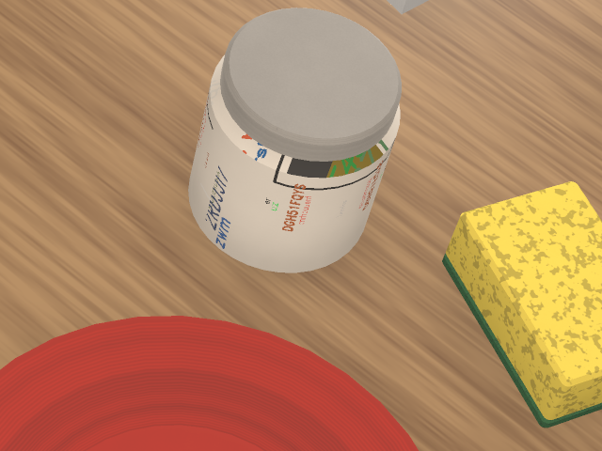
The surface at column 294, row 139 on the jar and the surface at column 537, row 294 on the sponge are 135 millimetres apart.
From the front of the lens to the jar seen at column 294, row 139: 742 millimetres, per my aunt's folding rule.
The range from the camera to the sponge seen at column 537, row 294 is 785 millimetres.
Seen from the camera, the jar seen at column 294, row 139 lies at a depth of 742 millimetres.
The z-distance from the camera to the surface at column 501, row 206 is 809 millimetres.
